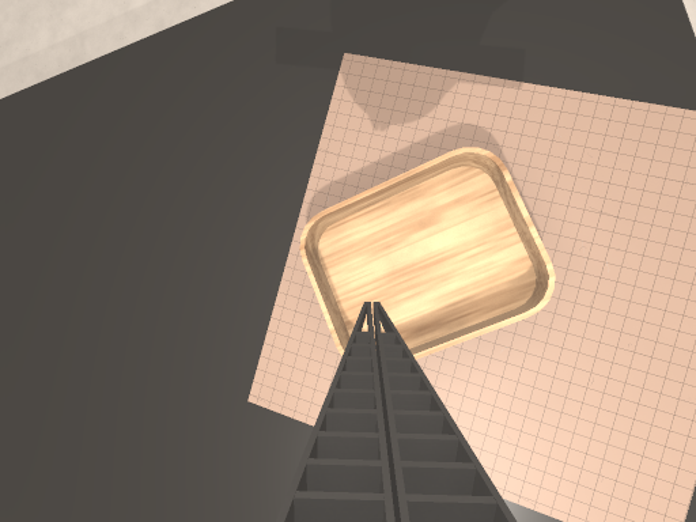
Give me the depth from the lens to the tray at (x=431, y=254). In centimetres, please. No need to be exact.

Seen from the camera, the tray at (x=431, y=254) lies at a depth of 33 centimetres.

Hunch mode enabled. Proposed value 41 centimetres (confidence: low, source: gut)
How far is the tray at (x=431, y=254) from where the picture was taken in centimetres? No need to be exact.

The tray at (x=431, y=254) is at a depth of 33 centimetres.

